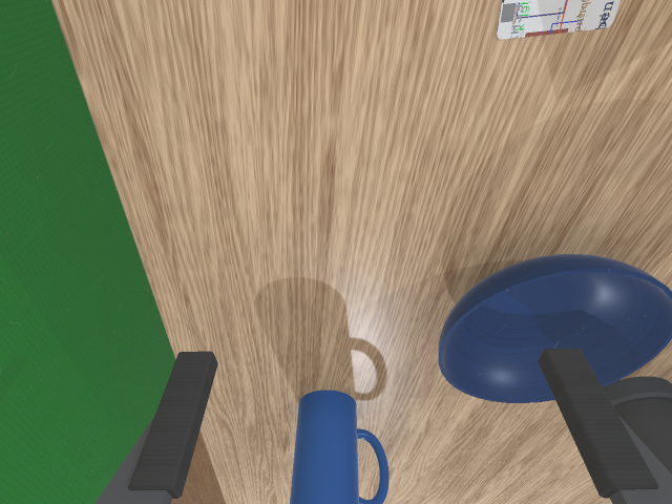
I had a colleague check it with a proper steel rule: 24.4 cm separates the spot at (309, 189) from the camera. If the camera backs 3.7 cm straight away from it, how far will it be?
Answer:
28.1 cm.
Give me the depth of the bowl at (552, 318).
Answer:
31.9 cm.
